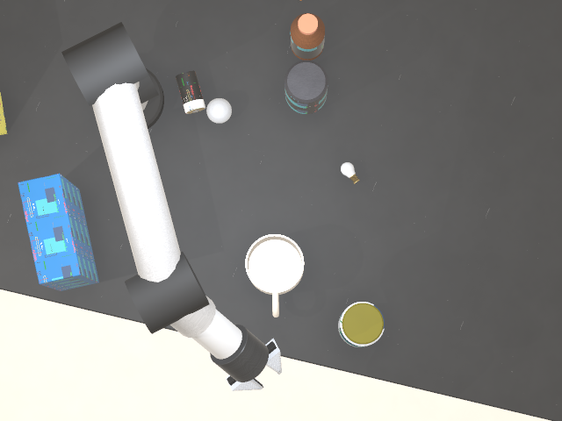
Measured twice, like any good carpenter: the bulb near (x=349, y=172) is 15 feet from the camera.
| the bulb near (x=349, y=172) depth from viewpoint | 15 feet |
